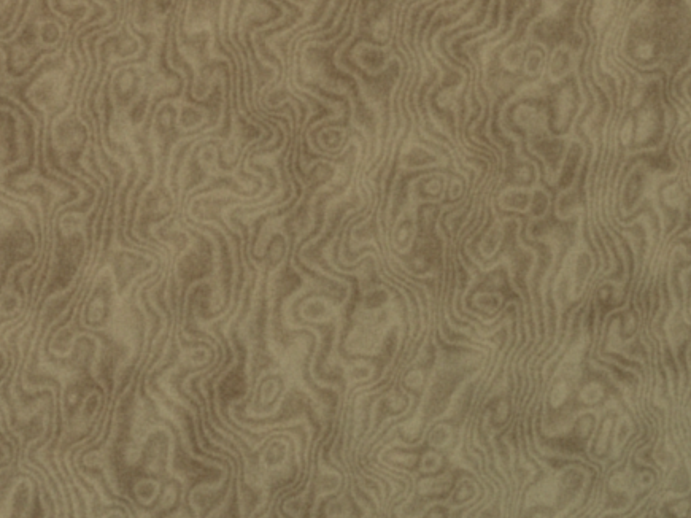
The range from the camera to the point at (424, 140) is 2.3 m.
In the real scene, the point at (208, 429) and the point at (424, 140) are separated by 0.24 m, point to point.
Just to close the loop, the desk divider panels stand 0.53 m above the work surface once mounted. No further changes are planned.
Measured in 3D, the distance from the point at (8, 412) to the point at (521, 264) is 0.41 m.
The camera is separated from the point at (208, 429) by 2.26 m.
